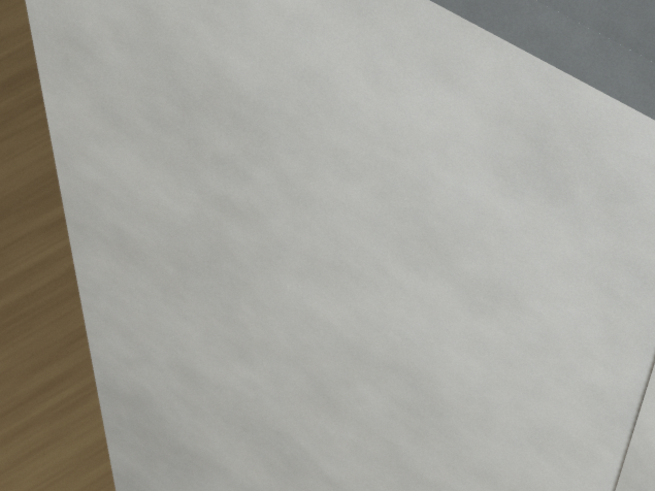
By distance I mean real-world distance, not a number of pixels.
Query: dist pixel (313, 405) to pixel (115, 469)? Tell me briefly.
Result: Around 0.26 meters.
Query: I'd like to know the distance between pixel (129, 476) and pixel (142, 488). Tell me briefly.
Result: About 0.01 meters.
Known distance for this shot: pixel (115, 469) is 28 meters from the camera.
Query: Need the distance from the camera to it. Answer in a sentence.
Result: I think there's been a mix-up: it looks like 1.184 meters, not 28 meters.
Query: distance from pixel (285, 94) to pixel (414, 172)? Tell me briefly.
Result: Somewhere around 0.053 meters.
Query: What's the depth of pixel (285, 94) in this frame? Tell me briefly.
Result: 0.755 meters or so.
